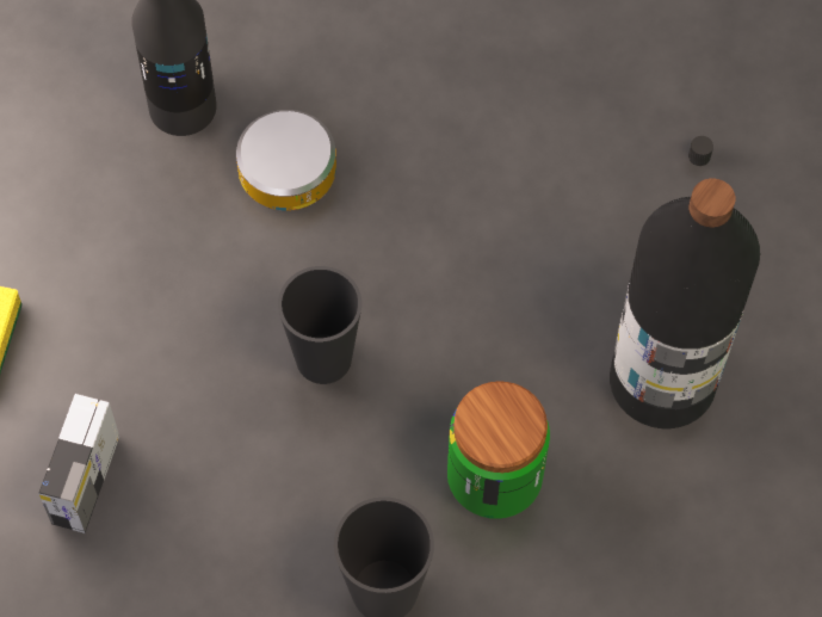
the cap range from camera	1.82 m
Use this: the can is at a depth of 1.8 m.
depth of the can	1.8 m
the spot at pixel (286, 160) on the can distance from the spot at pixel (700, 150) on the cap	0.35 m
